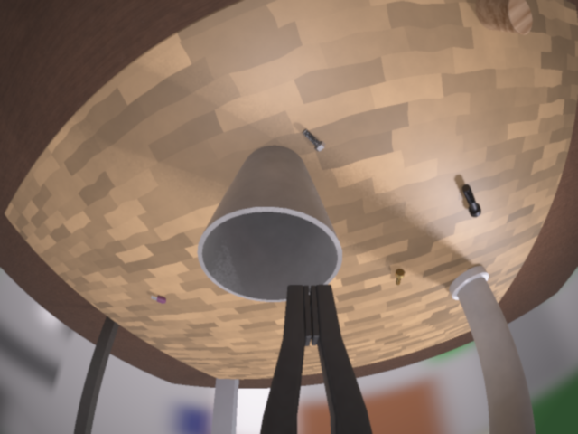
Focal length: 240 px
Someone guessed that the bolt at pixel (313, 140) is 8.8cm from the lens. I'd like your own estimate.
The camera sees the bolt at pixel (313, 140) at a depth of 20.5cm.
